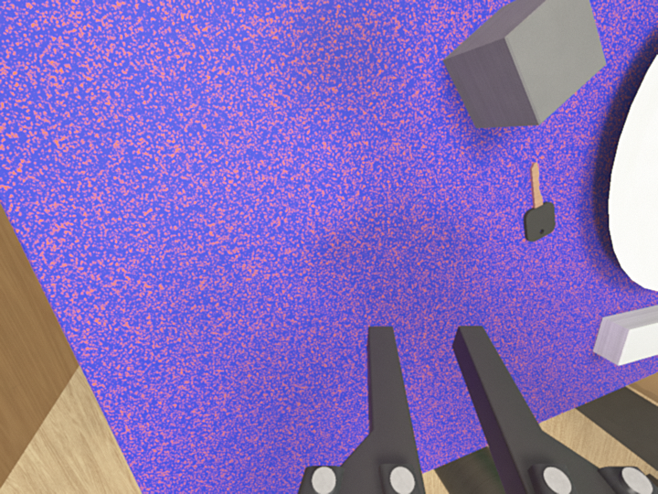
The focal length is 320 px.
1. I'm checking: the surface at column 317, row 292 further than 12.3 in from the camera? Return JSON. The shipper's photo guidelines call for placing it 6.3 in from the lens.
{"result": false}
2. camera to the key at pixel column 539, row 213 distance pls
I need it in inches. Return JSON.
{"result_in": 9.3}
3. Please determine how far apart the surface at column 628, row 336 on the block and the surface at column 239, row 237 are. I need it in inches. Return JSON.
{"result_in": 13.2}
